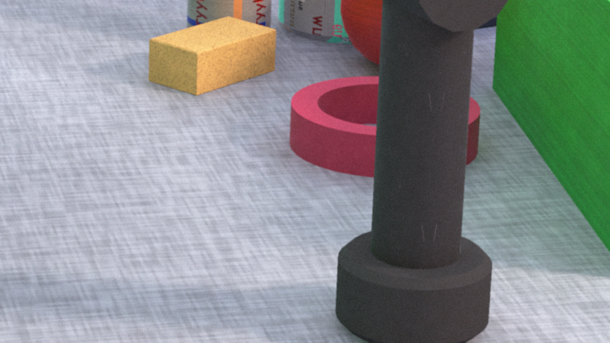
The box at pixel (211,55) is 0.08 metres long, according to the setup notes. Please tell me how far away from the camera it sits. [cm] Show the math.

True span ≈ 8.0 cm (given)
Opposite edges: (148, 74), (275, 37)
Apparent span = √((275 - 148)² + (74 - 37)²) = 132 px
Focal length ≈ 2380 px
Depth = focal length · true span / apparent span = 2380 · 8.0 / 132 = 144.2 cm
